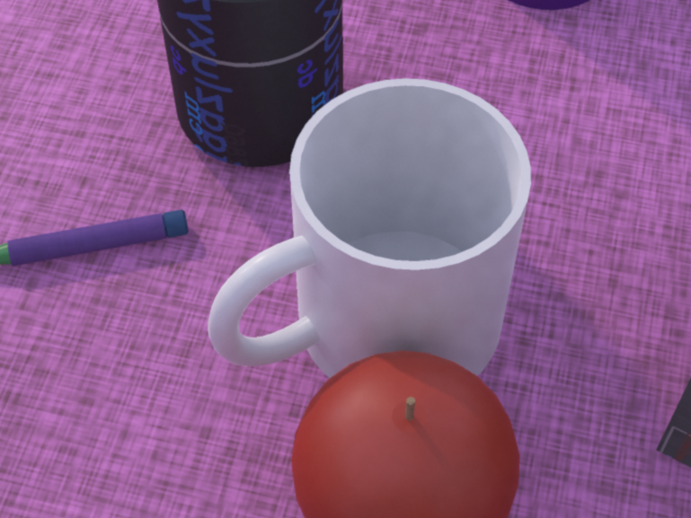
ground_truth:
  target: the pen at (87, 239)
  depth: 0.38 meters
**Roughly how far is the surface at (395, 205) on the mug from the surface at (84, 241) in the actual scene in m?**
0.095 meters

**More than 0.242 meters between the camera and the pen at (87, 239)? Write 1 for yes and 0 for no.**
1

